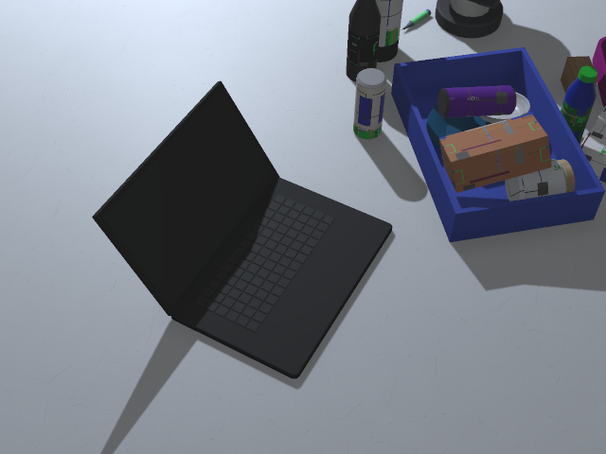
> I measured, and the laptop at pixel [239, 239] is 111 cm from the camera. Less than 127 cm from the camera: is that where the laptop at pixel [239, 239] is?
yes
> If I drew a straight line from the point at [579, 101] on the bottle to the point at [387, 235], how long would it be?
32 cm
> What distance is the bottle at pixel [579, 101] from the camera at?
116 cm
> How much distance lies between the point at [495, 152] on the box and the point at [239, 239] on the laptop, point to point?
34 cm
